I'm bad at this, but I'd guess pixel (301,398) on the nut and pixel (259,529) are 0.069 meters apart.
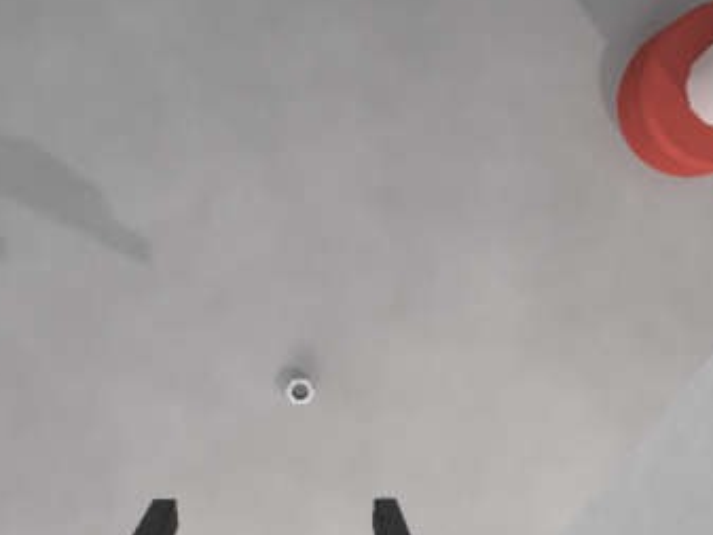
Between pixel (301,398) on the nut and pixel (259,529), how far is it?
It's about 0.096 meters.
